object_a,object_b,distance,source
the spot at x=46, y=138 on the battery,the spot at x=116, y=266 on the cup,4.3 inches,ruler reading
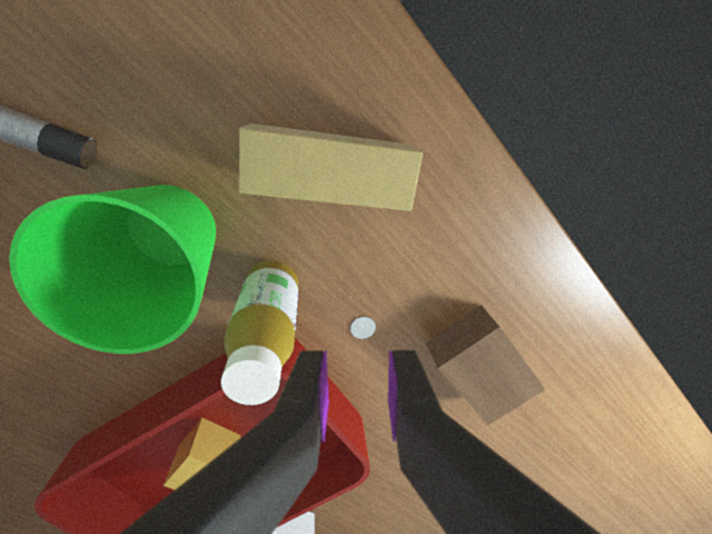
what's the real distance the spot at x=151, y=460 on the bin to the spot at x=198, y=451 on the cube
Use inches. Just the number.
4.1

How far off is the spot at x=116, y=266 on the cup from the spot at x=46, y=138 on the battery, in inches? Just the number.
4.3

